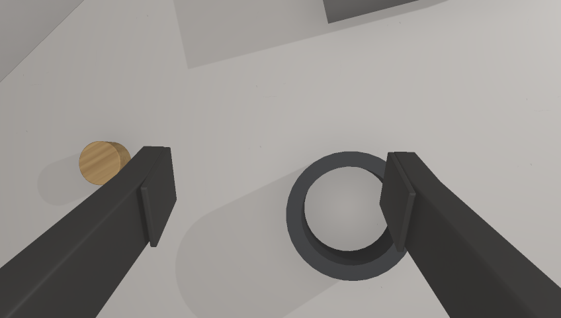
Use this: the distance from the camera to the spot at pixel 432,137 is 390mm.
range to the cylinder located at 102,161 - 403mm
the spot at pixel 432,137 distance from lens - 390mm
